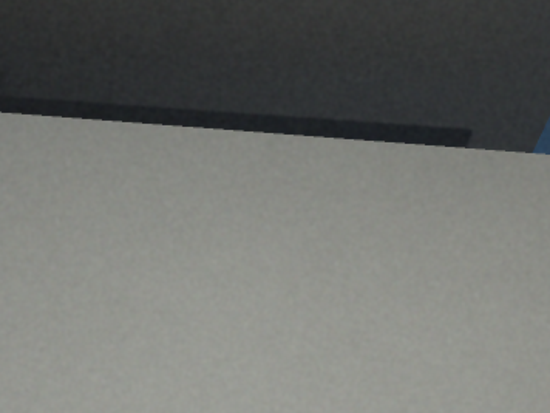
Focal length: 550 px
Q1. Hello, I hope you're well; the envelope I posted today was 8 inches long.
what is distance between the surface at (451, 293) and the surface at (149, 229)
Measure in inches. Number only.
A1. 7

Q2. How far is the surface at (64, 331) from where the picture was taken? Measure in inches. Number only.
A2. 10.9

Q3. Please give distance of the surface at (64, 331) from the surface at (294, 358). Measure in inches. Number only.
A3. 4.8

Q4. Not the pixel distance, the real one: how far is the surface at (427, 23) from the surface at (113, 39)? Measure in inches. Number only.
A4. 9.4

